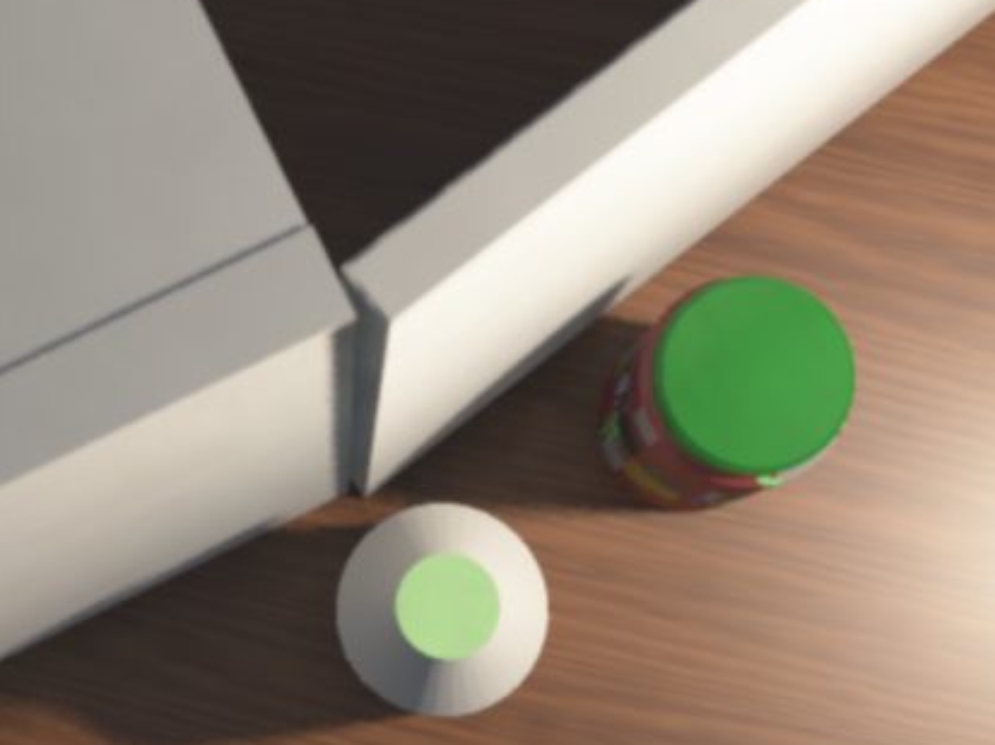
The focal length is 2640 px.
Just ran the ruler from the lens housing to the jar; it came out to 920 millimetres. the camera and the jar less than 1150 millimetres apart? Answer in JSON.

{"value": true}

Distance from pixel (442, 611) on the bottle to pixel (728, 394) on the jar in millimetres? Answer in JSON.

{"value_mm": 125}

